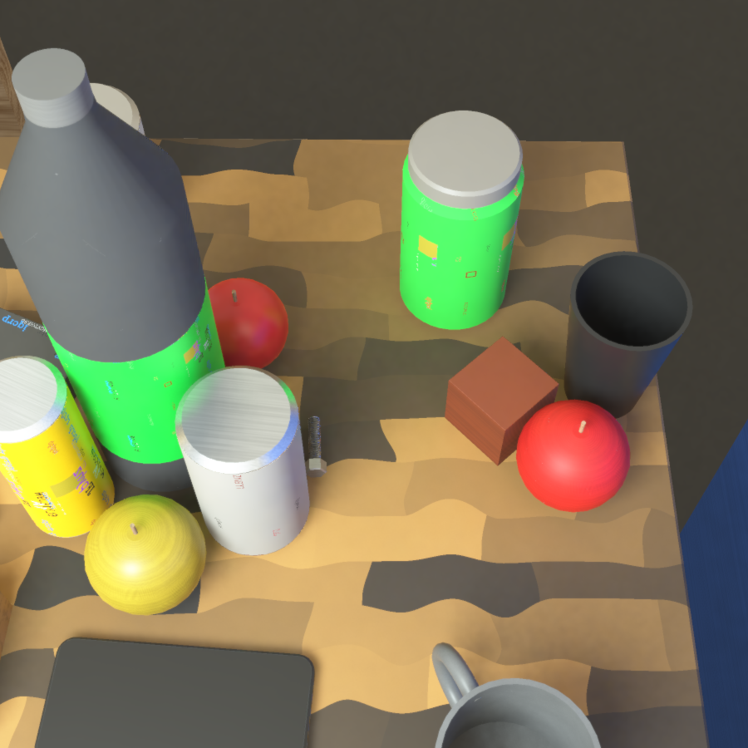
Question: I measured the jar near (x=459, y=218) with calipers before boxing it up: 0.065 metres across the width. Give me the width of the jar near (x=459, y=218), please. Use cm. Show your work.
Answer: Real span ≈ 6.5 cm, as given
No estimate is needed, so the answer is 6.5 cm.
